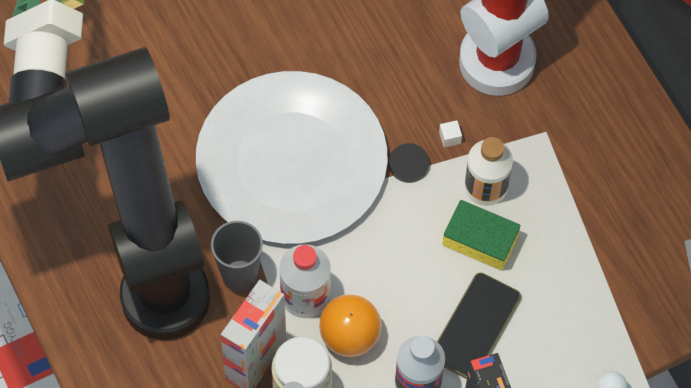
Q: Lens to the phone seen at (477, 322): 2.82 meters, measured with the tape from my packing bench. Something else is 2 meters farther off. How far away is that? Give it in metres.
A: 4.82
